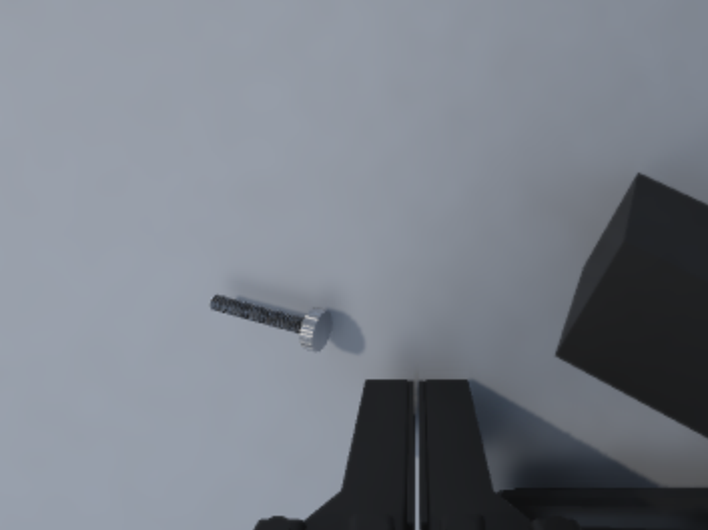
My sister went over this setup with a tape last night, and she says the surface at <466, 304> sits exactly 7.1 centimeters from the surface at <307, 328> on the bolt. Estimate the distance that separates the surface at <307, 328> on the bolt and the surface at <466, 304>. The answer is 7.1 centimeters.
